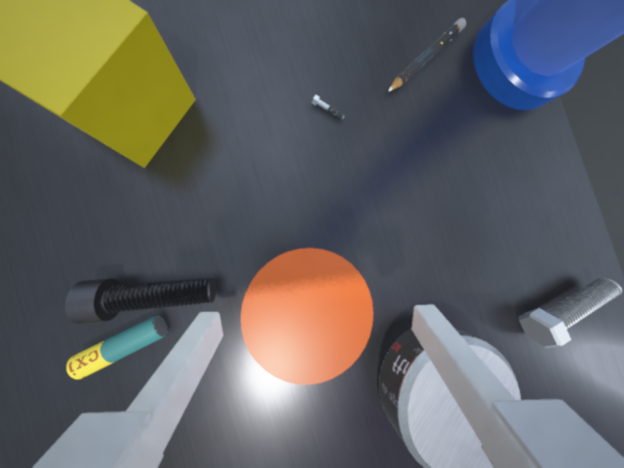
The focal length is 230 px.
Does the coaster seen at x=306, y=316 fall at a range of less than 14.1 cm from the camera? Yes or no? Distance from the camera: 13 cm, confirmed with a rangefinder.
Yes

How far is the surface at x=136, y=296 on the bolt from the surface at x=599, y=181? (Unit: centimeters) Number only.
153.8

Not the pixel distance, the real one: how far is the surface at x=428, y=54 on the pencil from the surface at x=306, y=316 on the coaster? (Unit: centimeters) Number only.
18.2

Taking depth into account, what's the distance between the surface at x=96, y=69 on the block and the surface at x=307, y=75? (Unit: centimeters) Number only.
10.5

